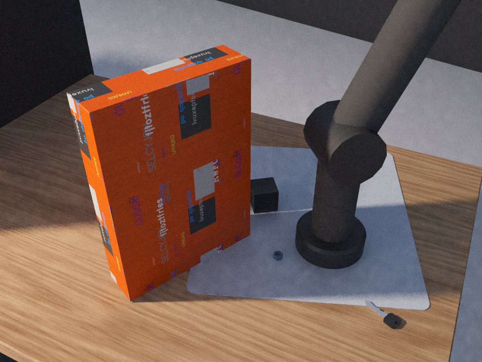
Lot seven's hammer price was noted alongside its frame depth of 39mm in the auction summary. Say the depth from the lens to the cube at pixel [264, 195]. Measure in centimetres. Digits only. 77.1
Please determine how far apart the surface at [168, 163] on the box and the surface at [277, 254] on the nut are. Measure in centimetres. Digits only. 23.2
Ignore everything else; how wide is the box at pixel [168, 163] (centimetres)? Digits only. 20.9
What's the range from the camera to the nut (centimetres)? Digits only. 71.7
